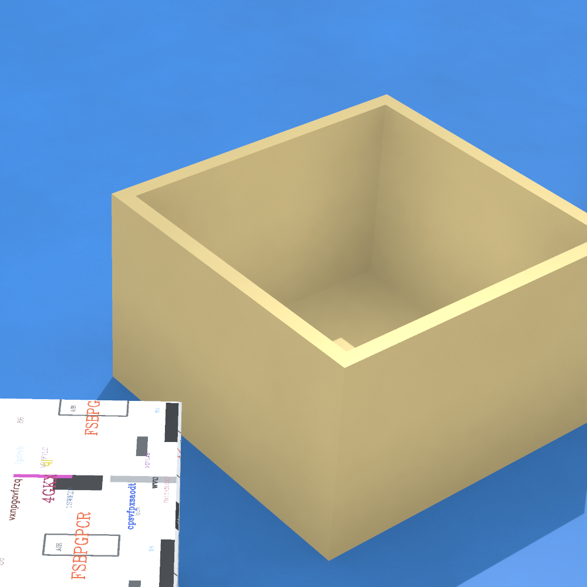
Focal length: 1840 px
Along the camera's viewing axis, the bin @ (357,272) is 639 millimetres out.
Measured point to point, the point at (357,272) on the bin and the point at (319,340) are 147 millimetres apart.
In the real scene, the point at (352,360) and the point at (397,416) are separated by 32 millimetres, point to point.
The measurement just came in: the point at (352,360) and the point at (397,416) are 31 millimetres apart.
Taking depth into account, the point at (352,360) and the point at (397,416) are 31 millimetres apart.
